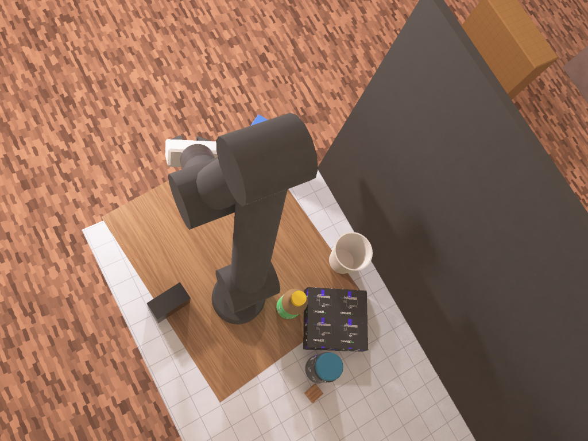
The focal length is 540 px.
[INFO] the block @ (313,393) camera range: 115.7cm.
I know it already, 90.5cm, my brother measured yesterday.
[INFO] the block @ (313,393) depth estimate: 90.5cm.
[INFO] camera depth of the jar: 85.3cm.
